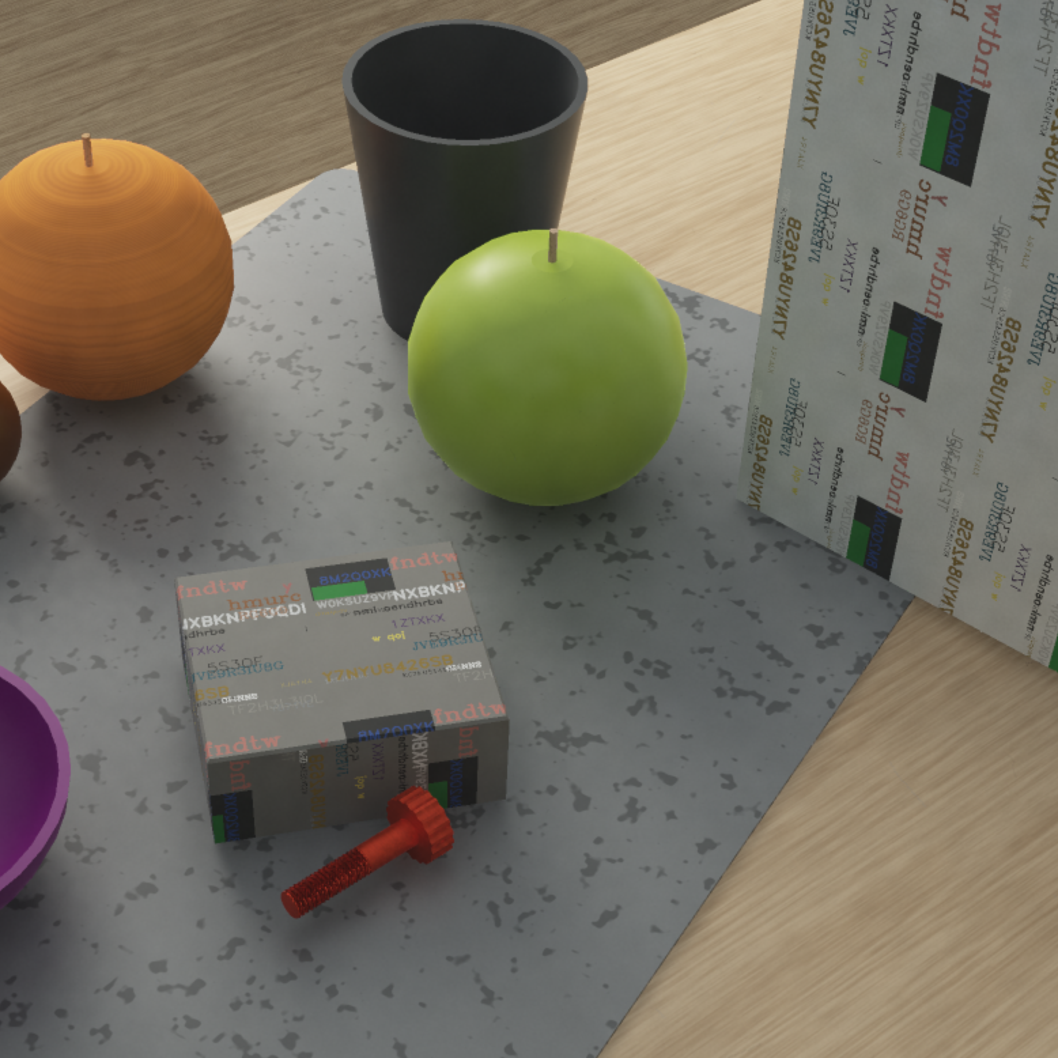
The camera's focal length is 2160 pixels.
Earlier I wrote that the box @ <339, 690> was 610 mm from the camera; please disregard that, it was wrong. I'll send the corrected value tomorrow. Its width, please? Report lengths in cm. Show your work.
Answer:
Depth ≈ 56.1 cm
Edges: (191, 711), (491, 665)
Apparent size = √((491 - 191)² + (711 - 665)²) = 304 px
Actual size = depth · apparent size / focal length = 56.1 · 304 / 2160 = 7.9 cm
